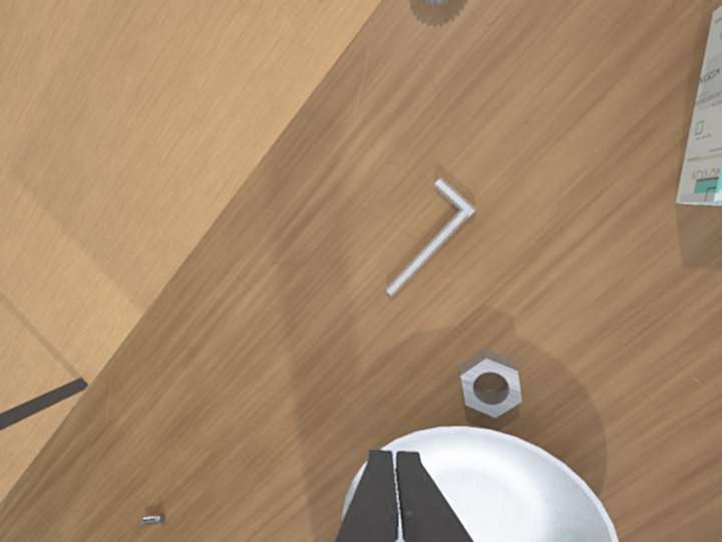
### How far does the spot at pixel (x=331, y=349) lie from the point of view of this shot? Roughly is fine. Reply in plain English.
Maybe 27 centimetres.

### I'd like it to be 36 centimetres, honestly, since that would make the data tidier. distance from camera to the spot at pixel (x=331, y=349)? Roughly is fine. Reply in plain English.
Its depth is about 27 centimetres.

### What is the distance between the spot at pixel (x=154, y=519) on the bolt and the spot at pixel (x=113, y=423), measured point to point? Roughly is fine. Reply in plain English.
My estimate is 9 centimetres.

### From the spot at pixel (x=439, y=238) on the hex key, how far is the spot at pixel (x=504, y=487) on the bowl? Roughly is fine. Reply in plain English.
About 17 centimetres.

